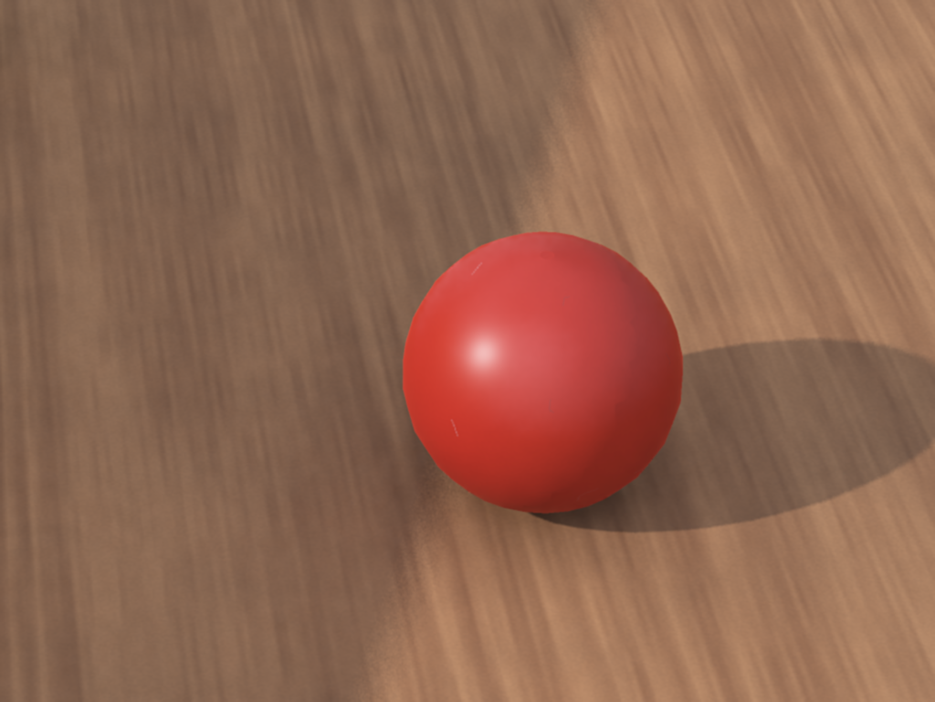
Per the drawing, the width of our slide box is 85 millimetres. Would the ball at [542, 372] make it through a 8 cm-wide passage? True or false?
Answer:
true
